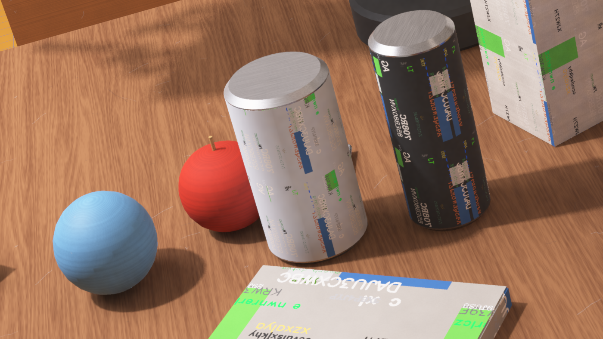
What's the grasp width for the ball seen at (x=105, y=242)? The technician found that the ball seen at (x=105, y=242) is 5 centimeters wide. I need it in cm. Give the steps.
Actual span = 5.0 cm, as given
No estimate is needed, so the answer is 5.0 cm.
